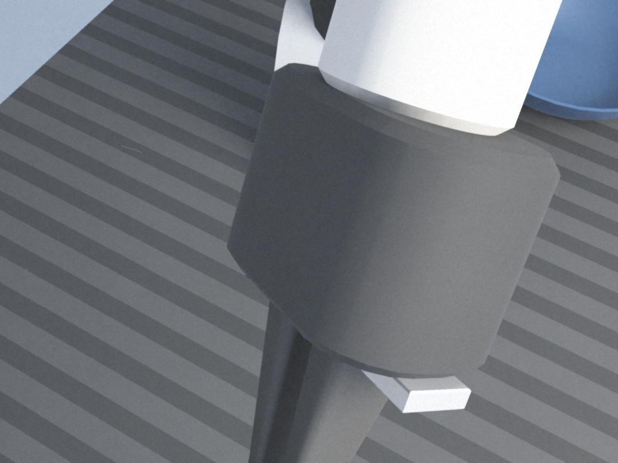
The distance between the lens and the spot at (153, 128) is 58.7 centimetres.
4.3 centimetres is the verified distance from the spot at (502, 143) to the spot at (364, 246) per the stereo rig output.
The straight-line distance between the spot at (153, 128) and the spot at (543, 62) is 33.2 centimetres.
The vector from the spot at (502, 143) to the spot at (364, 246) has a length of 4.3 centimetres.
